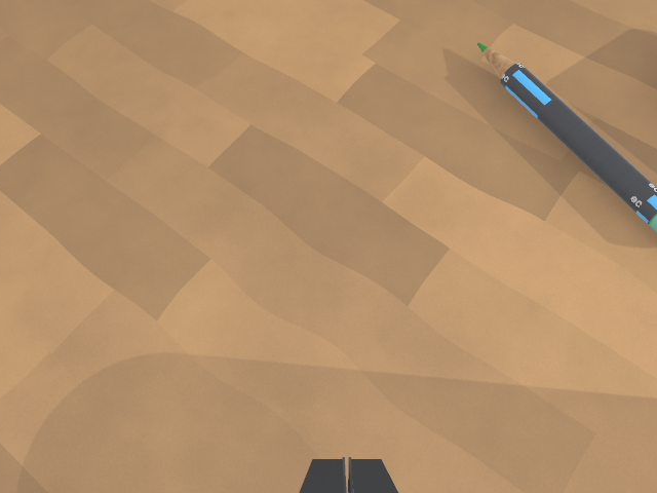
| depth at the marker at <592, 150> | 31.2 centimetres. |
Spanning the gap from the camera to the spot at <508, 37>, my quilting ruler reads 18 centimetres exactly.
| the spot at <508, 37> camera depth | 18 centimetres. |
